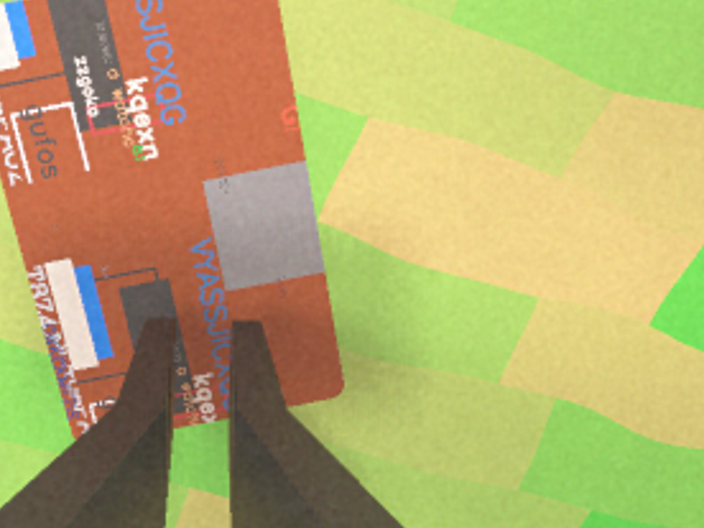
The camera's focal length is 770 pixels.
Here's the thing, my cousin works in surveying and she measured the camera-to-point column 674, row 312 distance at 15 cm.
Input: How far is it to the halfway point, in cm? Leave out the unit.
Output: 7.5
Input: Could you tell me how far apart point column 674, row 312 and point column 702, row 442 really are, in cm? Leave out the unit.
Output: 2.8
